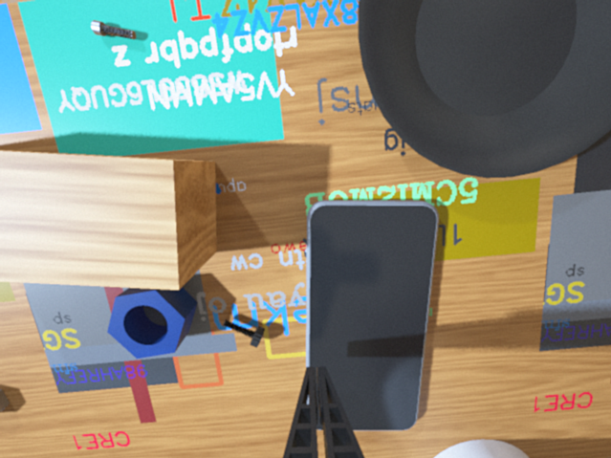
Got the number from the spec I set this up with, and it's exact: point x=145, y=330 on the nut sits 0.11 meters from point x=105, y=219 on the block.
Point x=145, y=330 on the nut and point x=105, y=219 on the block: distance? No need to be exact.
0.11 meters

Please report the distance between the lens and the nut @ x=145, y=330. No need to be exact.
0.22 meters

